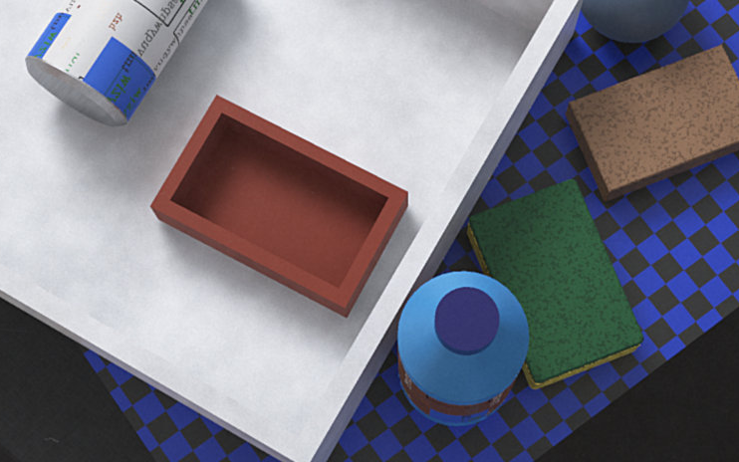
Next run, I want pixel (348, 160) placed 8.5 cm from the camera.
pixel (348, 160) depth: 85 cm.
